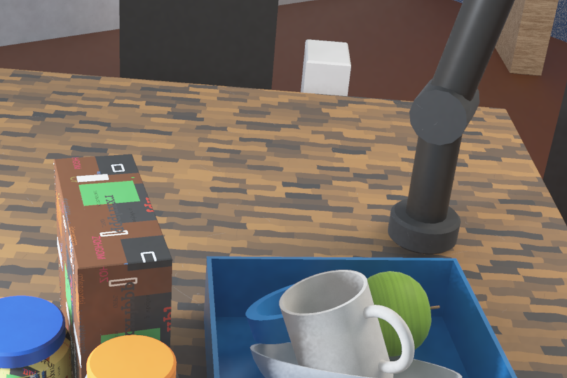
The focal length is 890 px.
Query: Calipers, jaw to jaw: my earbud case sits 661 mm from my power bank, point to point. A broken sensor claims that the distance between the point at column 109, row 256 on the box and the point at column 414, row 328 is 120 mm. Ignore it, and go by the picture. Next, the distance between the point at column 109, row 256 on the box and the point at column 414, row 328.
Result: 315 mm
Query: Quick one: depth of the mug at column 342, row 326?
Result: 720 mm
